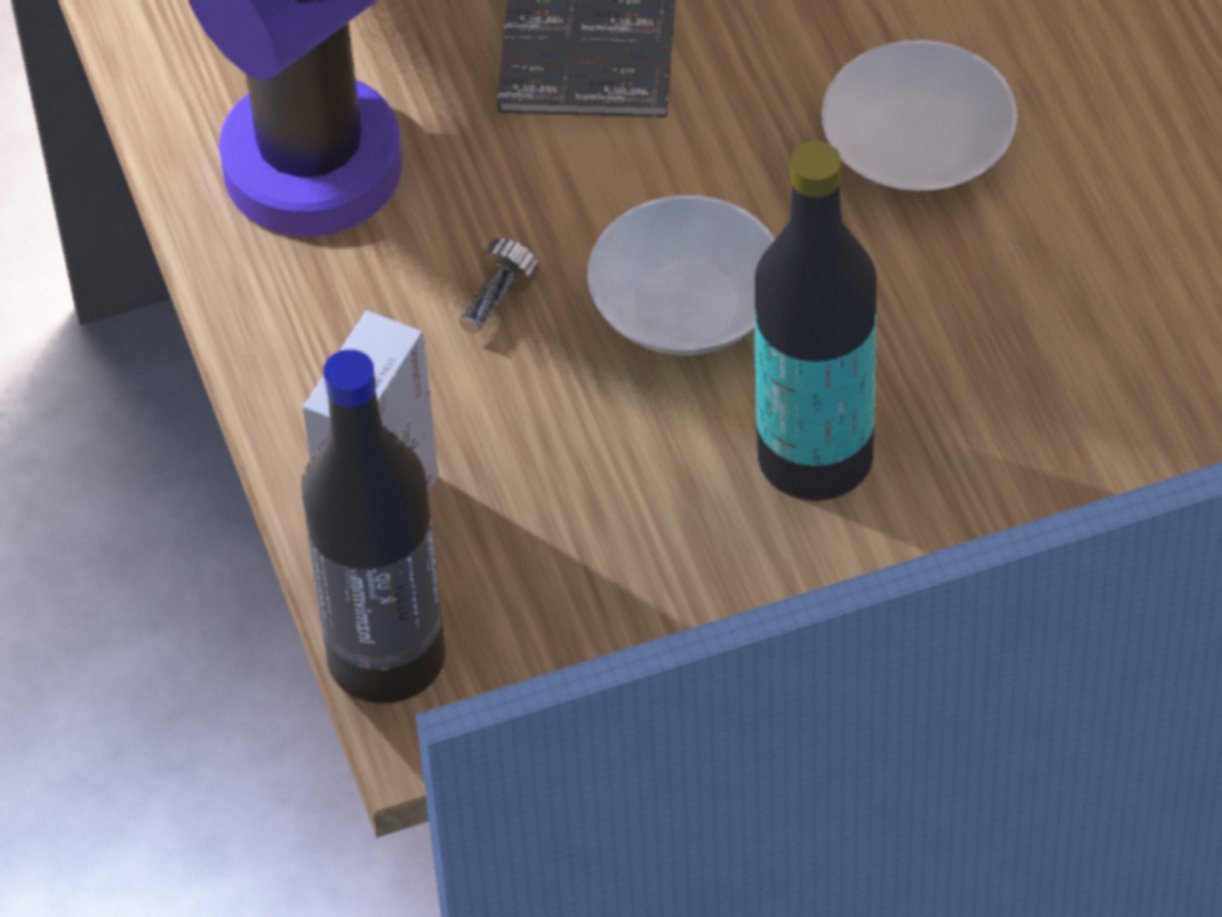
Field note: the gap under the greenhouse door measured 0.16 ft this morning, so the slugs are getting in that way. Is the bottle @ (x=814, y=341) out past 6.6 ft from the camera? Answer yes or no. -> yes
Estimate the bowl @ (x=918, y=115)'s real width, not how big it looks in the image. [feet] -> 0.4 ft, roughly.
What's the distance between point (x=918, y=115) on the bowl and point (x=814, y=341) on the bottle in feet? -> Around 1.2 ft, point to point.
